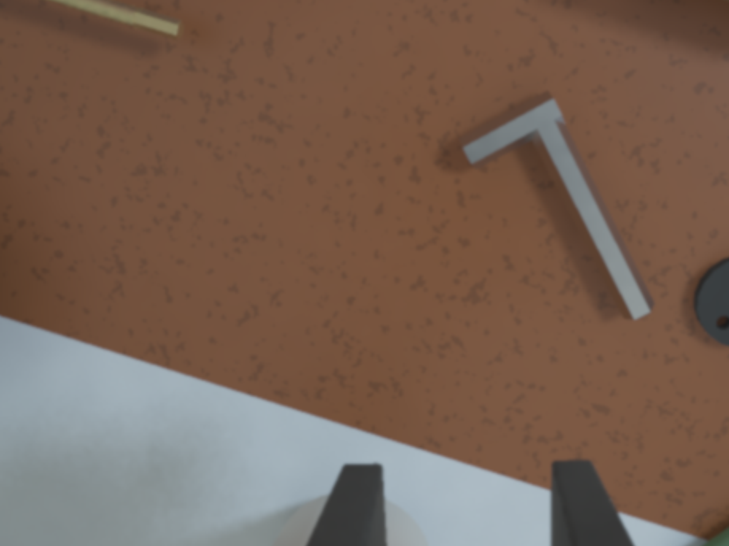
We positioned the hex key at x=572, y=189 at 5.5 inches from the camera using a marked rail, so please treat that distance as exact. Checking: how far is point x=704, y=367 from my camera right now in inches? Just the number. 6
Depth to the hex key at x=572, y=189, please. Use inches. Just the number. 5.5
